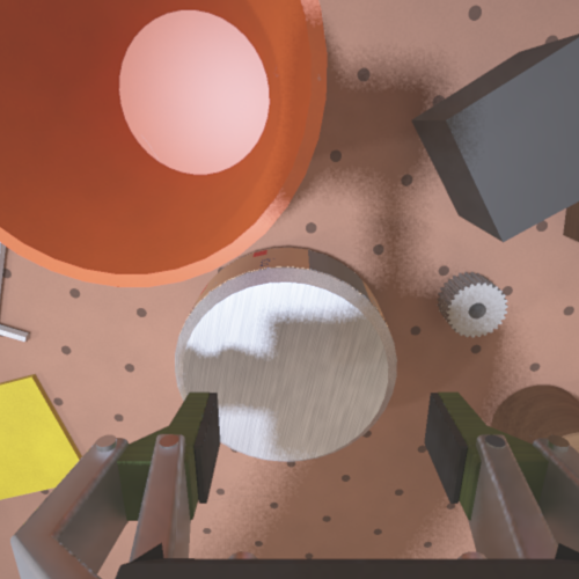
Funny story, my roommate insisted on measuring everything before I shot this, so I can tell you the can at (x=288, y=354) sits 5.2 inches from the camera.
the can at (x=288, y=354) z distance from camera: 5.2 inches
